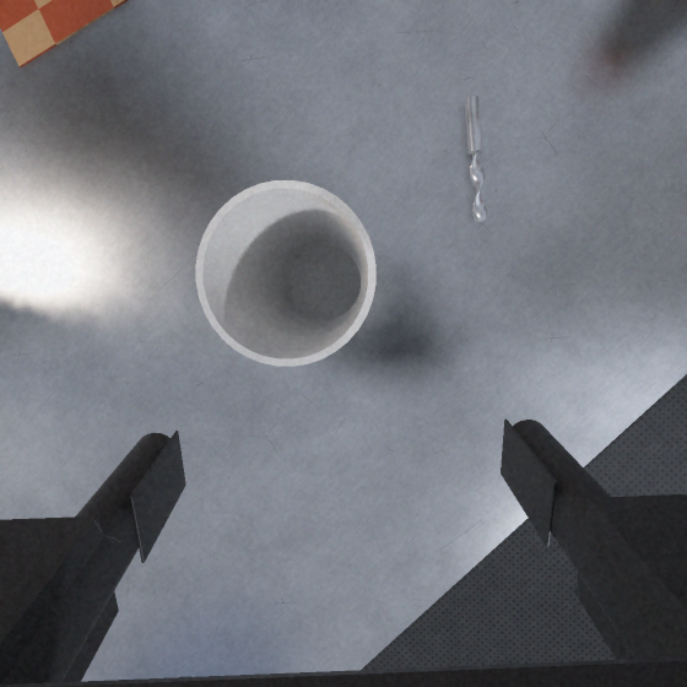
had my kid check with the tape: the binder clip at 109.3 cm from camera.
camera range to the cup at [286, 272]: 27.4 cm
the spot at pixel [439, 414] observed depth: 28.2 cm
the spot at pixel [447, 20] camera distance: 25.9 cm
